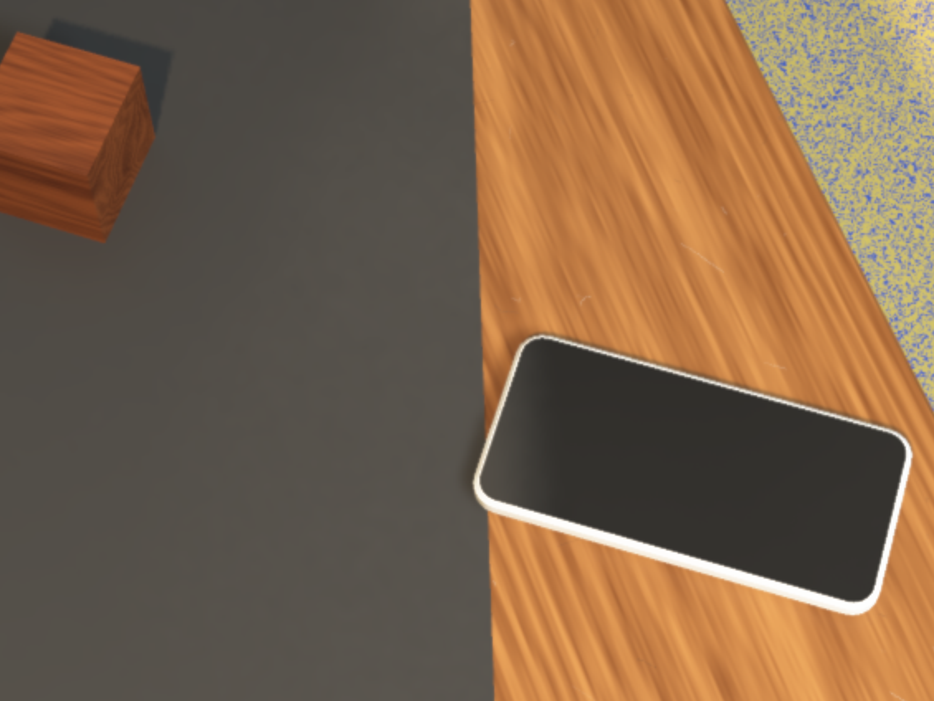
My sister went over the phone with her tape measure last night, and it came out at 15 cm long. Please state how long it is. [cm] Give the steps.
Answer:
Actual size ~ 15.0 cm, as given
There's nothing to calculate: the length is 15.0 cm.
